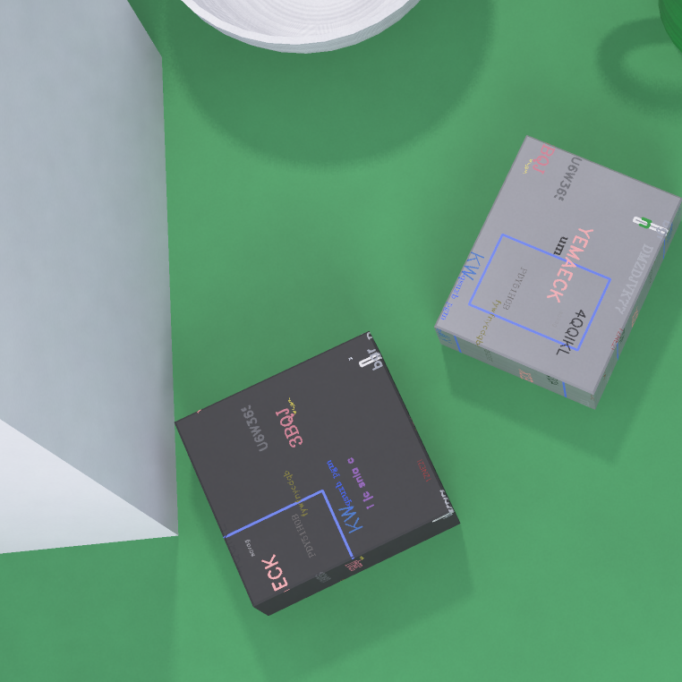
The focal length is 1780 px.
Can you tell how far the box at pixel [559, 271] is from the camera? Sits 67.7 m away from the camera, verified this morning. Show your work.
67.7 m can't be right, so I'll go by the picture.
Physical size ≈ 6.8 cm
Edge pixels: (479, 233), (641, 307)
Size in pixels = sqrt((641 - 479)^2 + (307 - 233)^2) = 178 px
Depth = focal length * physical size / size in pixels = 1780 * 6.8 / 178 = 68.0 cm
